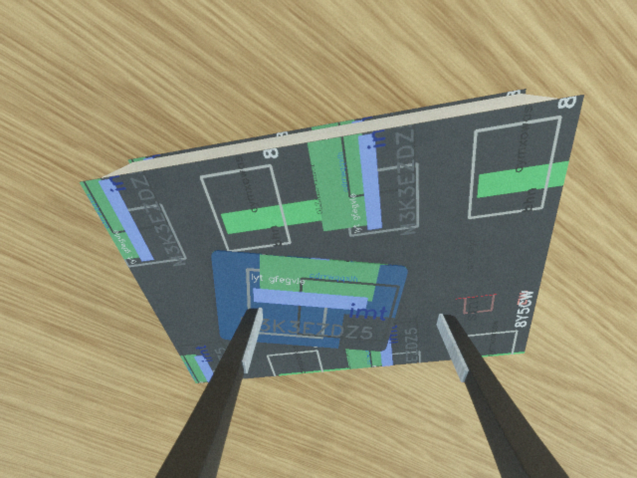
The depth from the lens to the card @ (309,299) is 14 cm.
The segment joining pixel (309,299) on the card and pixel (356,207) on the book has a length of 5 cm.
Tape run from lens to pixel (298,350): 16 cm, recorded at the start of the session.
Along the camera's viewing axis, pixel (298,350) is 16 cm out.
